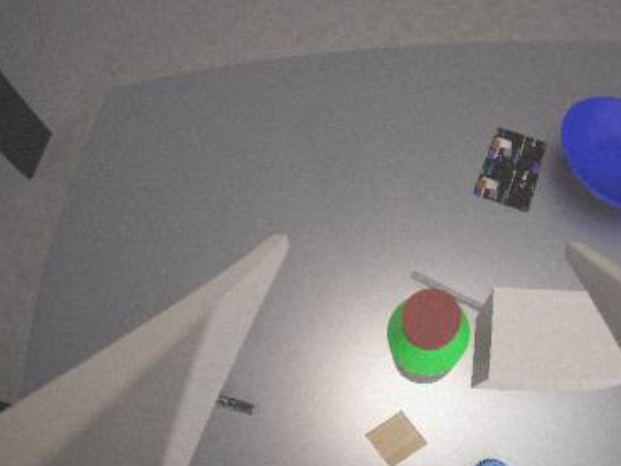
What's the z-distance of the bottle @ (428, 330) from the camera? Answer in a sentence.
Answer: That's 19.2 centimeters.
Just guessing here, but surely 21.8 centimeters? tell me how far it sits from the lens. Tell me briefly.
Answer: Maybe 19.2 centimeters.
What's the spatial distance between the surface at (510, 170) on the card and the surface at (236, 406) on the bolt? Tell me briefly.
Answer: Roughly 31.4 centimeters.
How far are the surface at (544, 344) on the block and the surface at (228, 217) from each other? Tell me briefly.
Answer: roughly 29.3 centimeters
